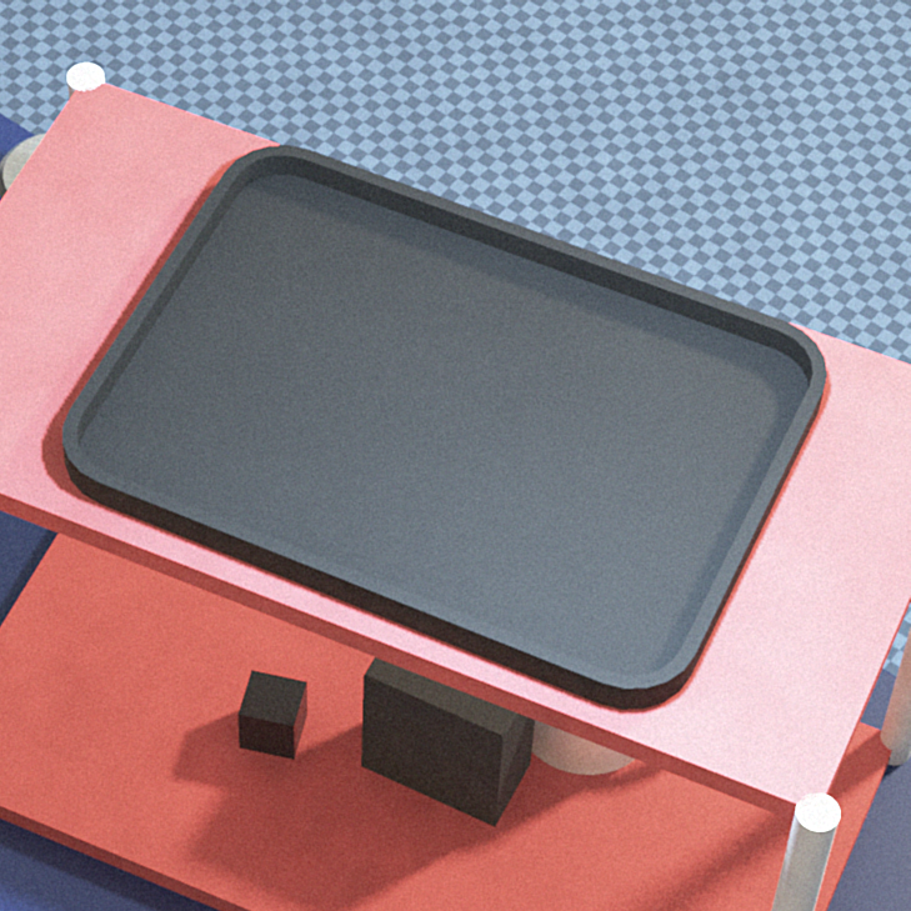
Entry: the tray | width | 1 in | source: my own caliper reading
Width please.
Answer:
It looks closer to 1 ft, so I'd double-check that 1 in.
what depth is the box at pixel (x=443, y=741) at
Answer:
Approx. 5.1 ft
